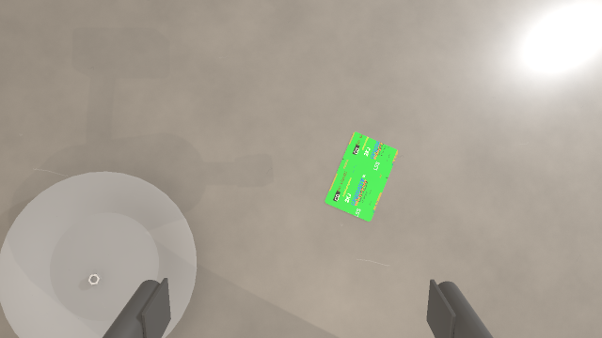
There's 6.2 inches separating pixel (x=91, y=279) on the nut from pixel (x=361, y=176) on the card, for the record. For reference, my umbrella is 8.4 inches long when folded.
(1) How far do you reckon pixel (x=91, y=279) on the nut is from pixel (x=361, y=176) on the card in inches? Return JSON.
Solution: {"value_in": 6.2}
